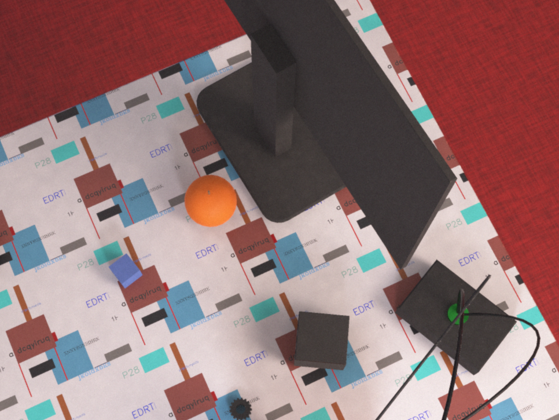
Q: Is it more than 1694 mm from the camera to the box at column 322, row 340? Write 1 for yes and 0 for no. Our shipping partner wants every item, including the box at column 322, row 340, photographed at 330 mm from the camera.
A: 0
